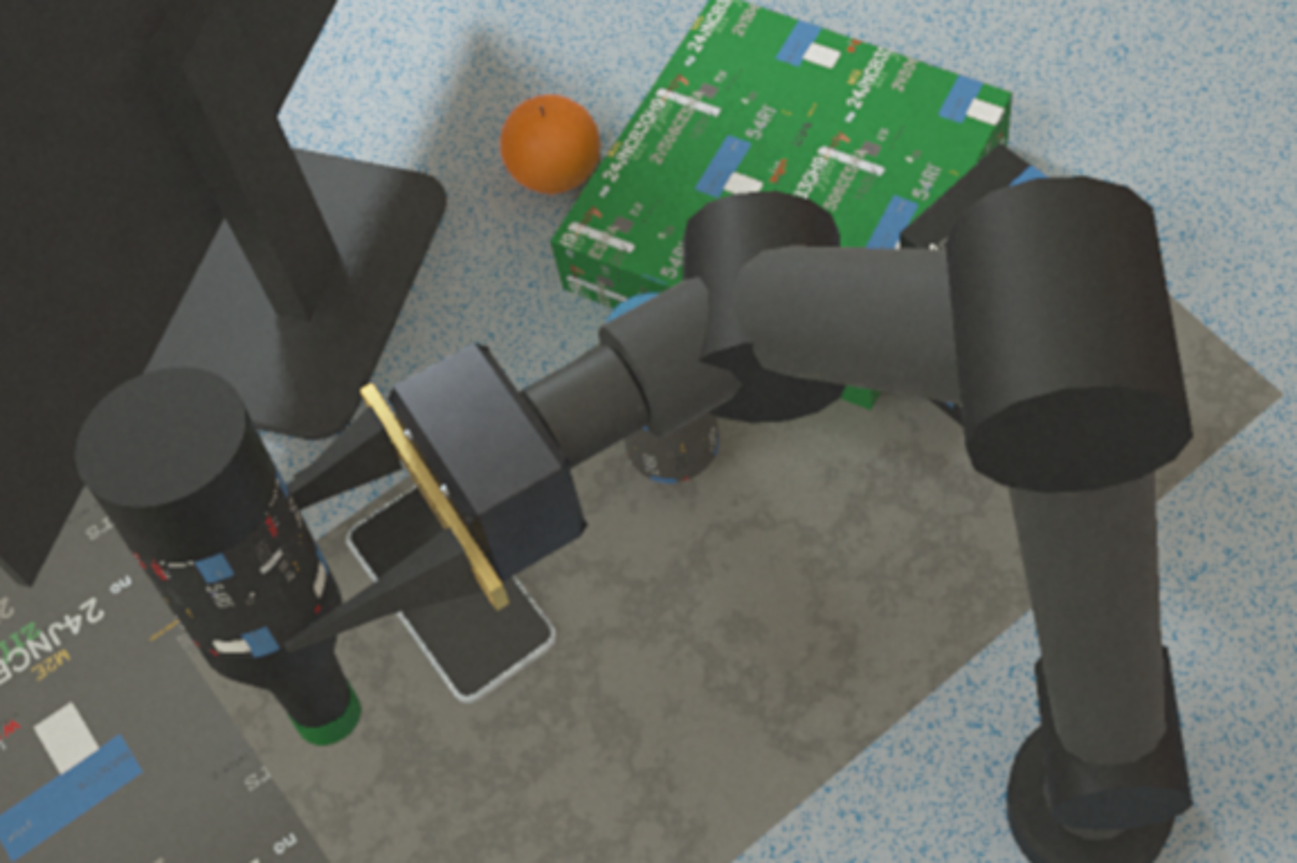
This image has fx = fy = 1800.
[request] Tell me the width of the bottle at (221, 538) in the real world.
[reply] 0.058 metres
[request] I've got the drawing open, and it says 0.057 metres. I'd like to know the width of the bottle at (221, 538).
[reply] 0.057 metres
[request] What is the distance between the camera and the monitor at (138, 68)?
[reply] 0.999 metres
